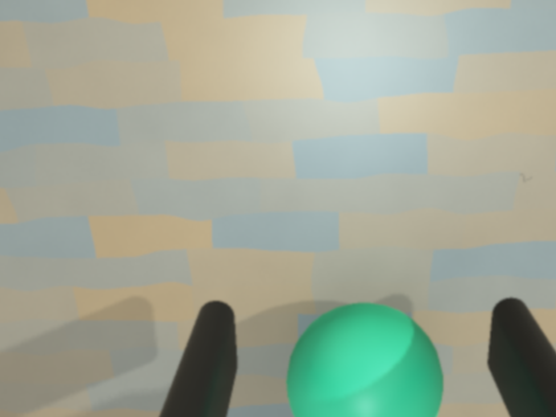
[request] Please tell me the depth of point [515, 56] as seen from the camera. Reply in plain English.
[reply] I'd say 16.2 cm.
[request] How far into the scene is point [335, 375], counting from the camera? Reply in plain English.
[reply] 15.5 cm.
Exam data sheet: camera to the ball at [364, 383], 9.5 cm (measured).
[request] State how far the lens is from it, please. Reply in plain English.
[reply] It's 9.5 cm, as stated.
